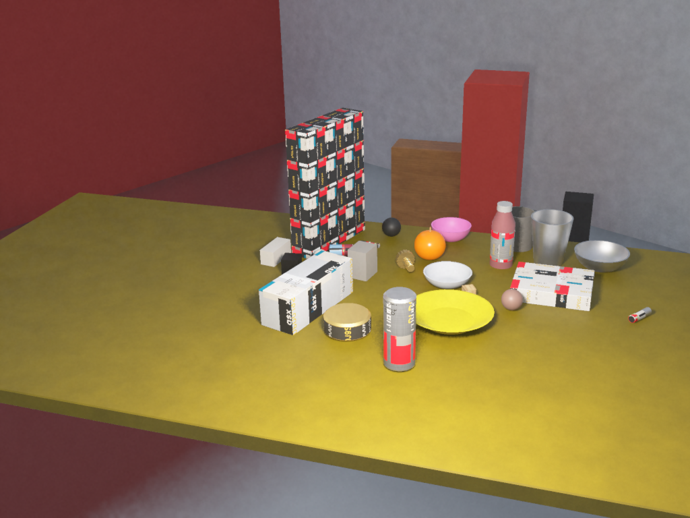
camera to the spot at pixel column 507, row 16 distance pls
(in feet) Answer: 13.7
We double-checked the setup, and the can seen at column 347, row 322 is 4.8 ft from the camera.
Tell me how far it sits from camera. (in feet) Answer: 4.8
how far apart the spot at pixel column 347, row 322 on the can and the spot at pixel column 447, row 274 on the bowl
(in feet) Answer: 1
